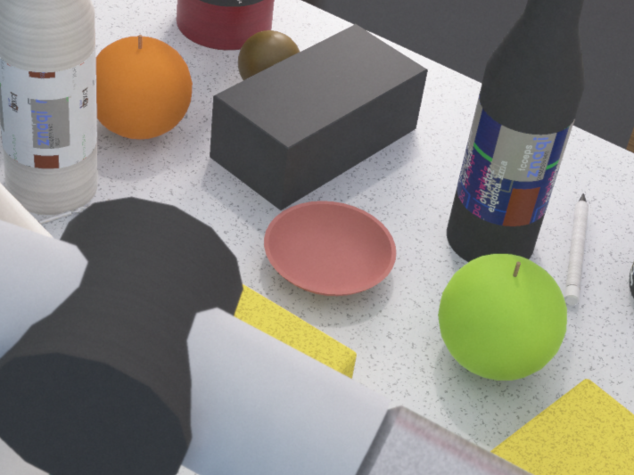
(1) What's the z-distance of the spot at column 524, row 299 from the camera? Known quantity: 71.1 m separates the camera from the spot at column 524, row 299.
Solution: That 71.1 m doesn't fit this picture. I'd estimate 71.1 centimeters.
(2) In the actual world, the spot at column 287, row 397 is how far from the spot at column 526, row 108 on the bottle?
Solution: About 45.6 centimeters.
